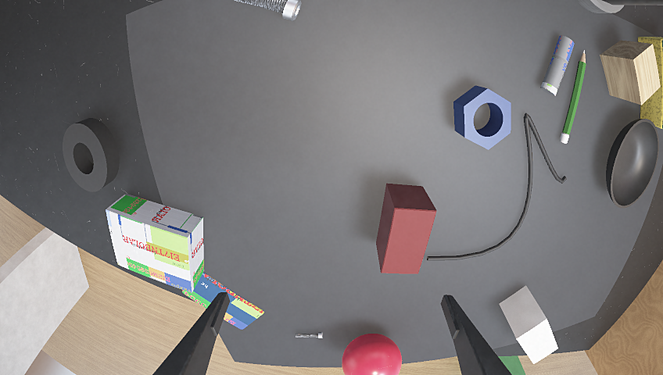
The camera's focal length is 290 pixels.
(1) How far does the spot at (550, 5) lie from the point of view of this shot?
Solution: 15 centimeters
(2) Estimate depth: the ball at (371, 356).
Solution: 25.2 centimeters
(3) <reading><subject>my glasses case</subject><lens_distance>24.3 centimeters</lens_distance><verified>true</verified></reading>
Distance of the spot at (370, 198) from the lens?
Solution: 22.7 centimeters
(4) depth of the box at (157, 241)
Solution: 21.2 centimeters
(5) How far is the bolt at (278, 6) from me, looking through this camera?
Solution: 15.8 centimeters
